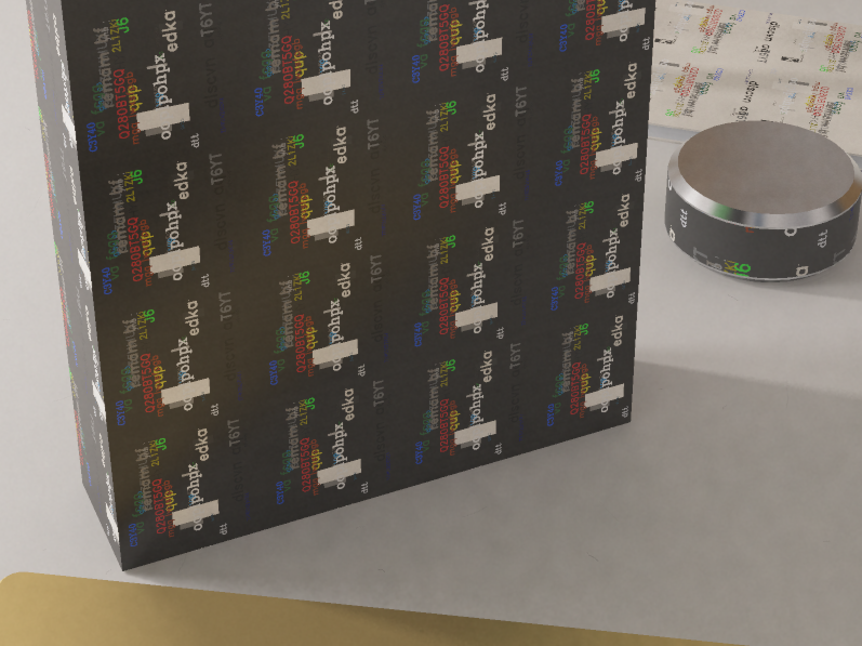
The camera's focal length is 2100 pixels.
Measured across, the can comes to 8.2 centimetres.
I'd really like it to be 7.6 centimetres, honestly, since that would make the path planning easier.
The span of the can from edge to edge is 8.2 centimetres.
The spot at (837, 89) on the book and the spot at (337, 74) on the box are 40.7 centimetres apart.
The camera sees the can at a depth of 89.2 centimetres.
